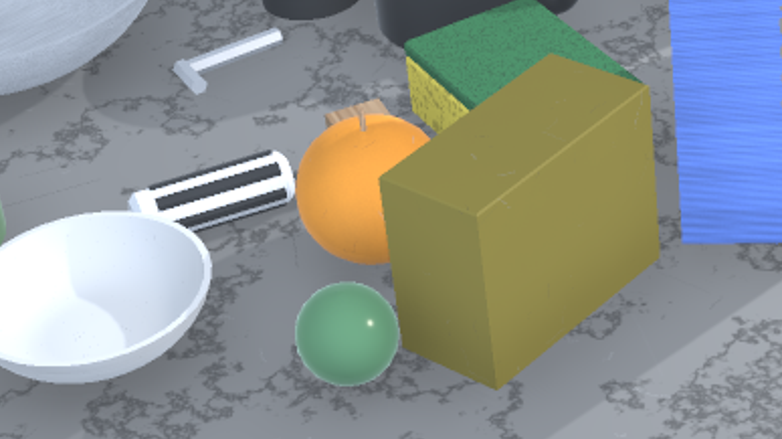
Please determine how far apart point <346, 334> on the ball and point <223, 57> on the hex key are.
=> around 26.8 cm
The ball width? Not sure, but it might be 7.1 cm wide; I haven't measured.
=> around 3.8 cm
